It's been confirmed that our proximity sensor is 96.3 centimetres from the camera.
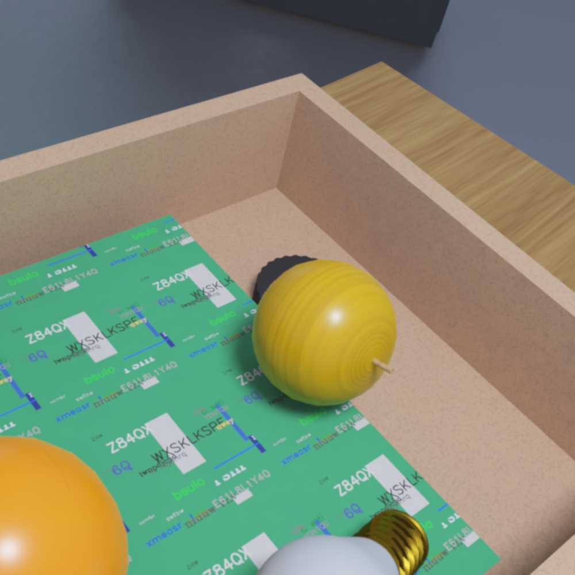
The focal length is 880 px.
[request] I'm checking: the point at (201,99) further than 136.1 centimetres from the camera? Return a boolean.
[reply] True
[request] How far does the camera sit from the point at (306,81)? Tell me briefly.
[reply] Measured from the camera, the point at (306,81) is 51.2 centimetres away.
